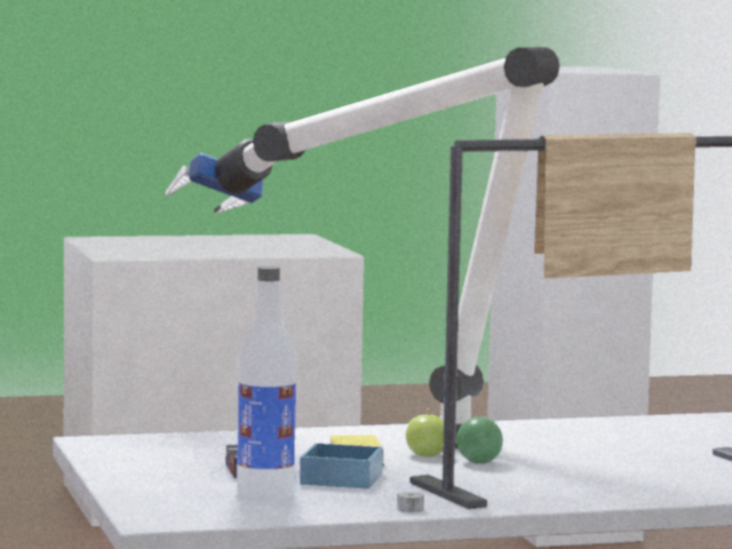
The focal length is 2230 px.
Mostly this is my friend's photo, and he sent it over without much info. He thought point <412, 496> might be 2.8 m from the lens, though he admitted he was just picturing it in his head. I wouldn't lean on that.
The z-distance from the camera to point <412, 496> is 2.9 m.
